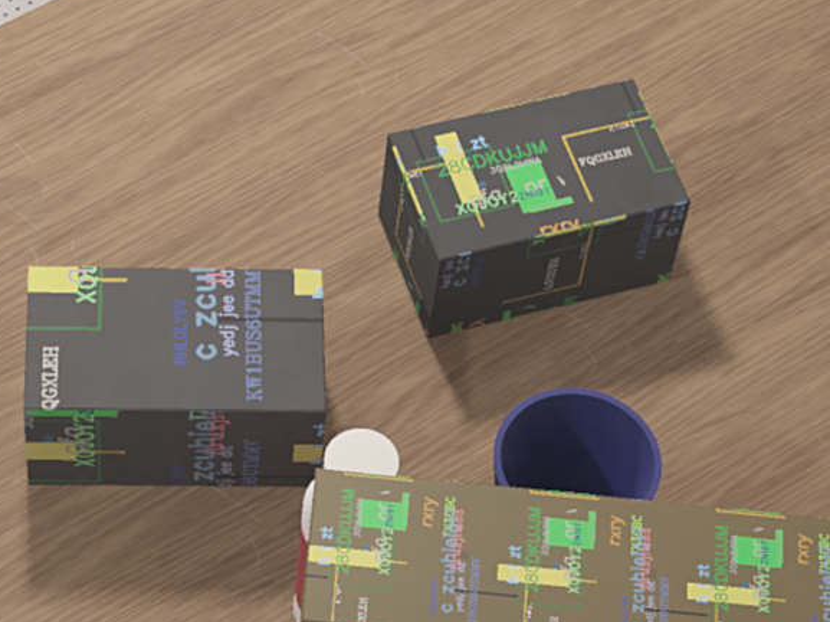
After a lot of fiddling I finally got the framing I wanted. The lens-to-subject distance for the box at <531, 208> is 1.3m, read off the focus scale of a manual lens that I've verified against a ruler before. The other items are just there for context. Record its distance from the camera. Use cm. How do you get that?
Depth = 130.0 cm (as stated)
There's nothing to calculate: the depth is 130.0 cm.
